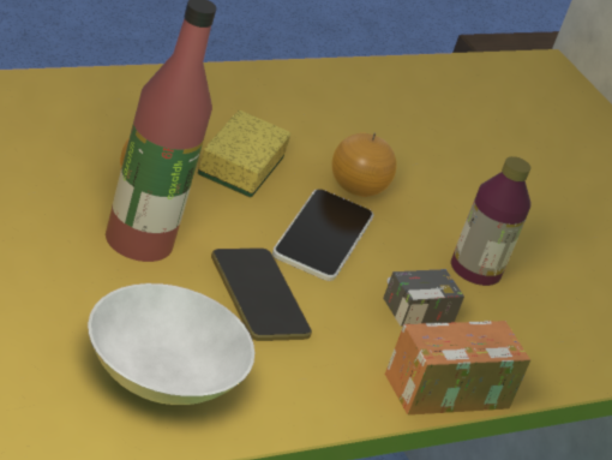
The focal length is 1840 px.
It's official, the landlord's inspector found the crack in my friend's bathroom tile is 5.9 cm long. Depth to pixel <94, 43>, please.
The depth is 387 cm.
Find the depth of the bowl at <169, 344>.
The depth is 188 cm.
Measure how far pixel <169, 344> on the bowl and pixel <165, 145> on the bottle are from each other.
It's about 20 cm.
